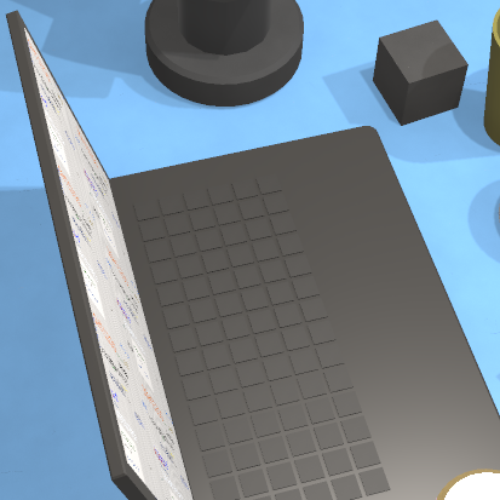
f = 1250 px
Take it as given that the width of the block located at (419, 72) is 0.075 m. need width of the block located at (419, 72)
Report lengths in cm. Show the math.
Physical span ≈ 7.5 cm (as stated)
There's nothing to calculate: the width is 7.5 cm.
